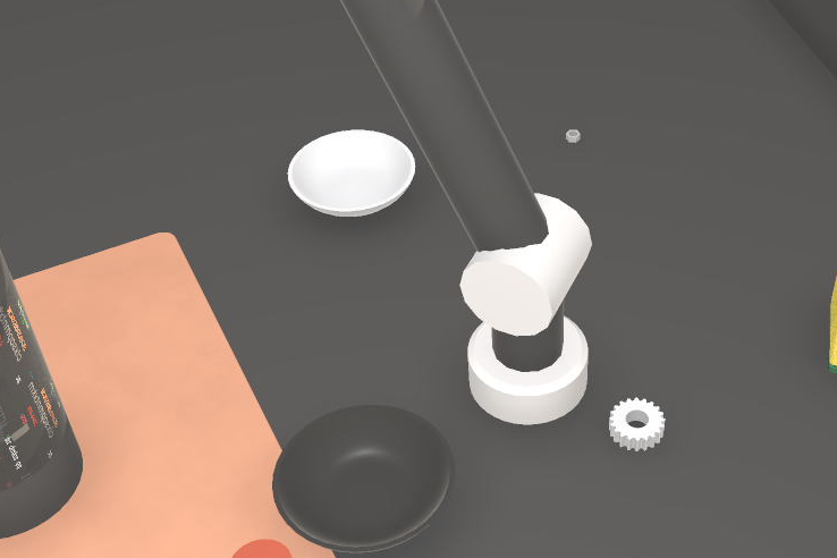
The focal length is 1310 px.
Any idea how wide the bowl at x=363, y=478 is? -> 0.104 m, roughly.
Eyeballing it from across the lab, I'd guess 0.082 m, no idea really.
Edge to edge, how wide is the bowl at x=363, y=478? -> 0.104 m
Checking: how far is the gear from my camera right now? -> I'd estimate 0.795 m.
